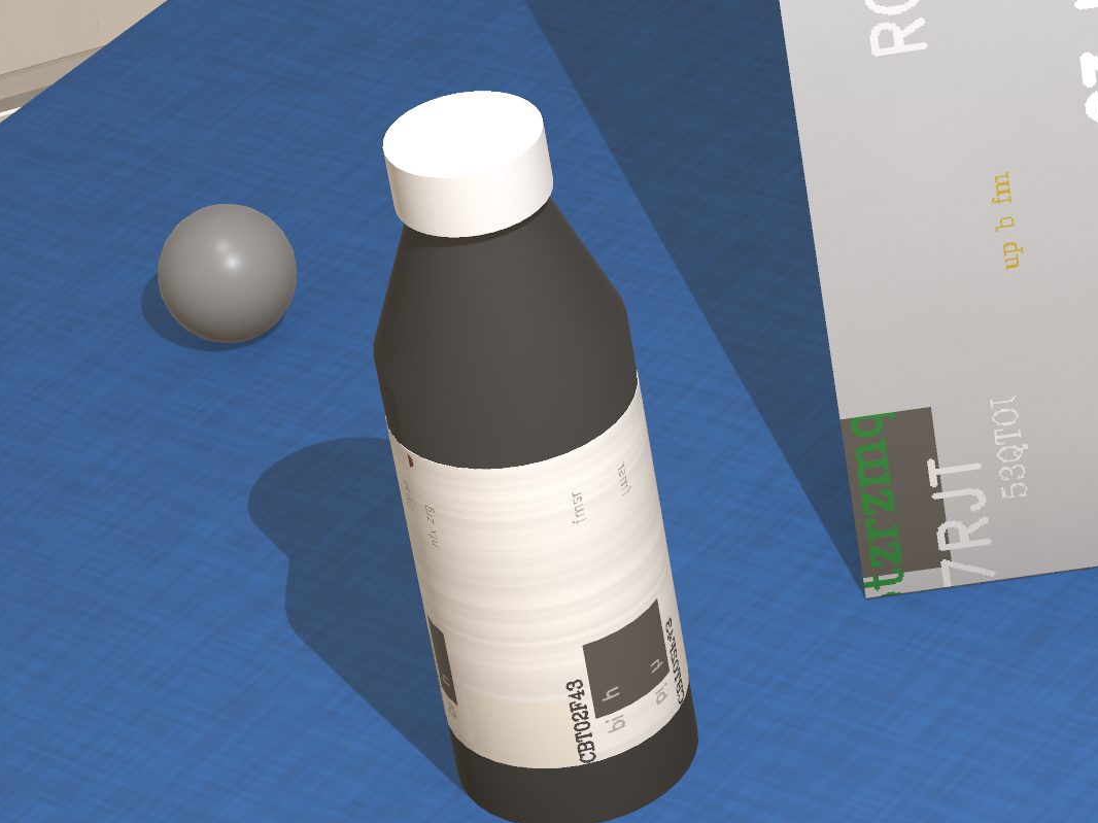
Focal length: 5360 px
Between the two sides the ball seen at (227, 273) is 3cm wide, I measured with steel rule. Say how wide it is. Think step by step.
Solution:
Actual size ~ 3.0 cm (as stated)
Answer: 3.0 cm
